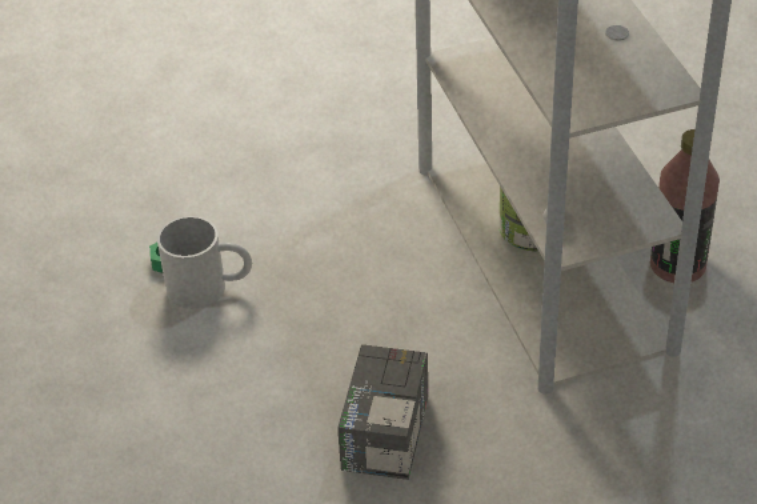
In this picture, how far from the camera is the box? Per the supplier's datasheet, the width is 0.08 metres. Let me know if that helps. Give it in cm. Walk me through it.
Real size ≈ 8.0 cm (given)
Endpoints: (346, 402), (421, 420)
Size in the image = sqrt((421 - 346)^2 + (420 - 402)^2) = 77 px
Focal length ≈ 1600 px
Depth = focal length * real size / size in the image = 1600 * 8.0 / 77 = 166.2 cm
